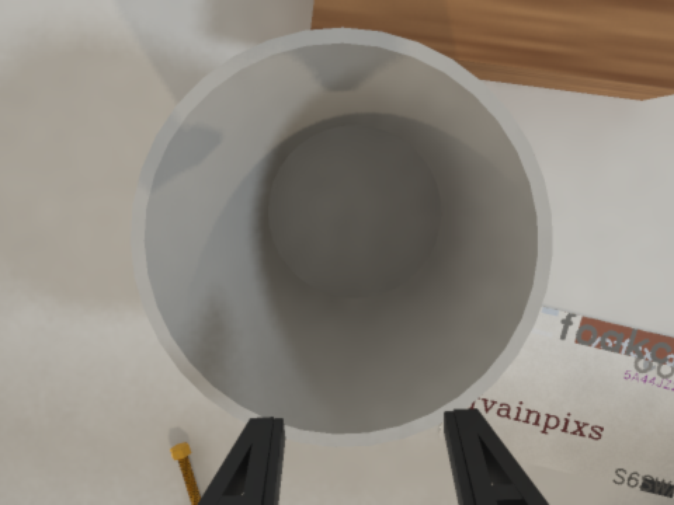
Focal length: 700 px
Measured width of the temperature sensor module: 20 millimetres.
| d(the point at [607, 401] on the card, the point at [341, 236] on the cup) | 105 millimetres |
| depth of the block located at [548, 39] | 182 millimetres |
